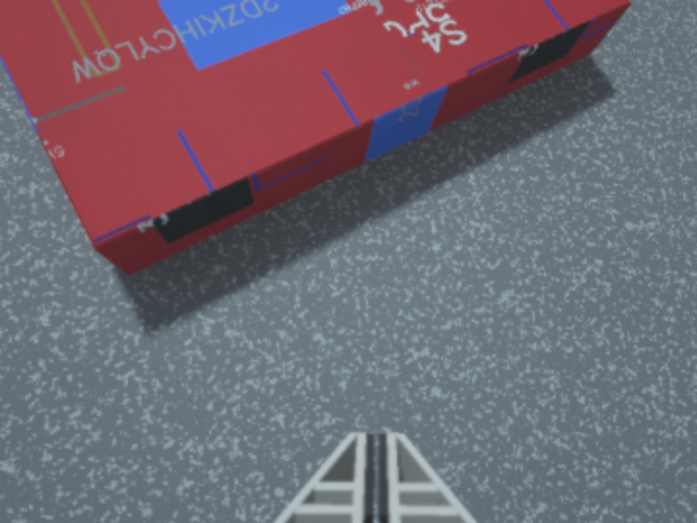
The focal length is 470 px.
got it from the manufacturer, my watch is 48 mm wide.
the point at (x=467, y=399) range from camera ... 156 mm
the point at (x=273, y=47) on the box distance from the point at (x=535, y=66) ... 100 mm
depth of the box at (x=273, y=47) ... 157 mm
